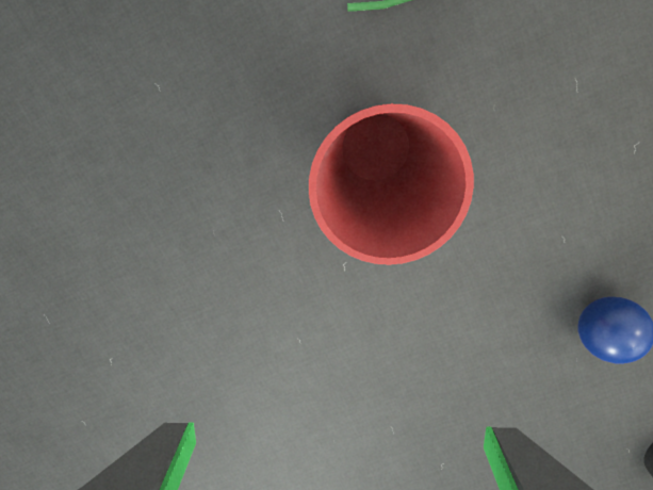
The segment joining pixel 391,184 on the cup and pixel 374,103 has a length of 5 cm.
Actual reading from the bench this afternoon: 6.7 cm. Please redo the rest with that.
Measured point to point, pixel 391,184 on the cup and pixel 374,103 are 6.7 cm apart.
